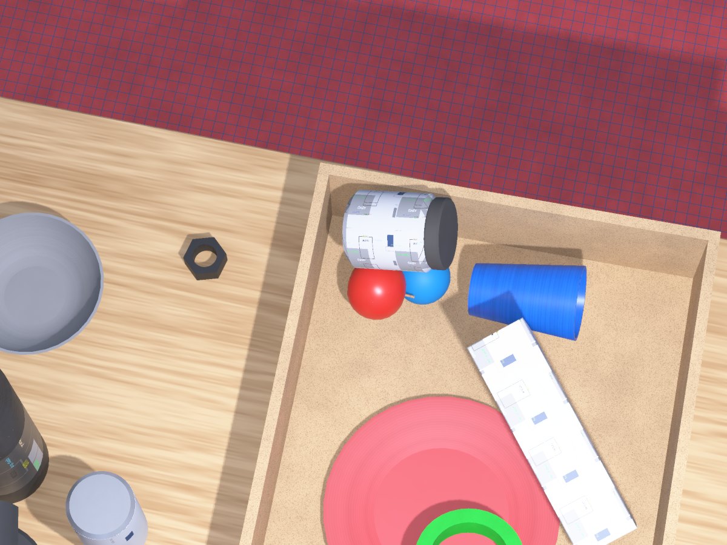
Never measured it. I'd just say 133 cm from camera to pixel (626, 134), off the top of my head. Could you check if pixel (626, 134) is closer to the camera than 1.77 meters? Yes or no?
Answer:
No.
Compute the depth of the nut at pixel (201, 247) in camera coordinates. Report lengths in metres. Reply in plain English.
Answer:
Roughly 2.29 meters from the viewpoint.
